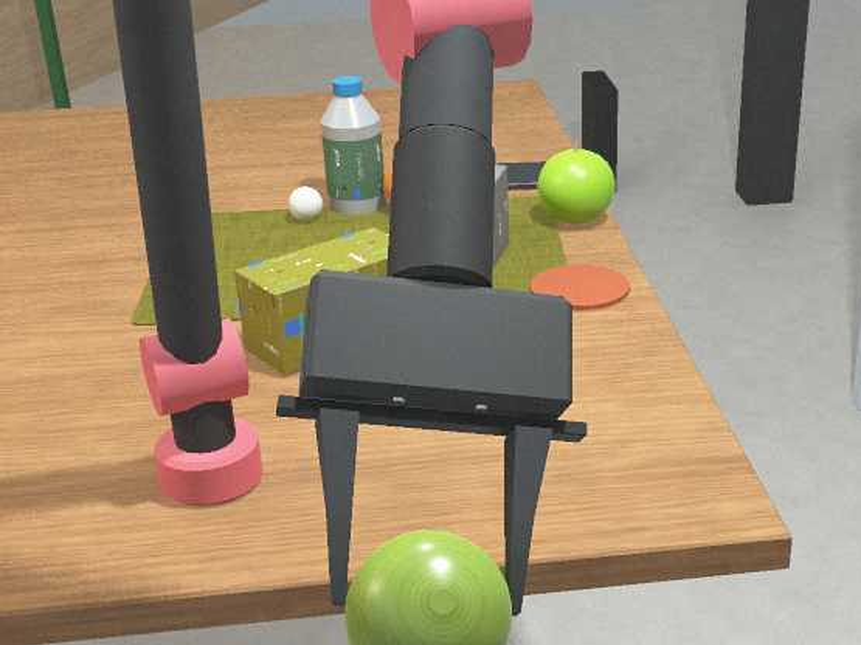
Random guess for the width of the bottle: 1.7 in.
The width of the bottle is 2.4 in.
